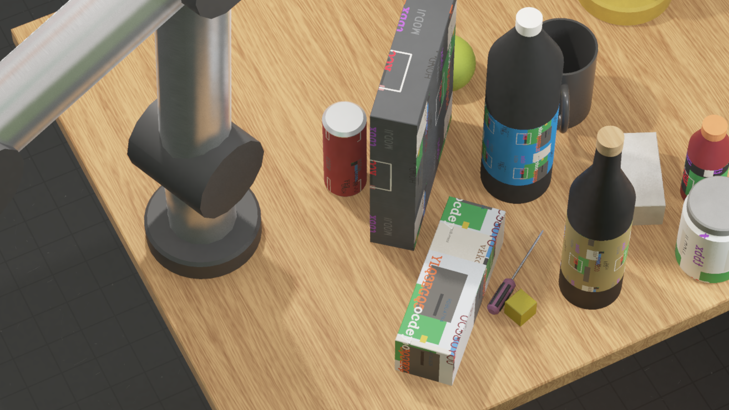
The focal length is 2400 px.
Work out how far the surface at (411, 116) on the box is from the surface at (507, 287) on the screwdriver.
Close to 0.9 ft.
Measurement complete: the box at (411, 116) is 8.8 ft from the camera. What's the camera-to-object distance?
Based on your figure, 8.8 ft.
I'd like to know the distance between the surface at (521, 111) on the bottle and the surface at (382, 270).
Straight line: 0.9 ft.
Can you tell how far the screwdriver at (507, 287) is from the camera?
The camera is 9.3 ft from the screwdriver at (507, 287).
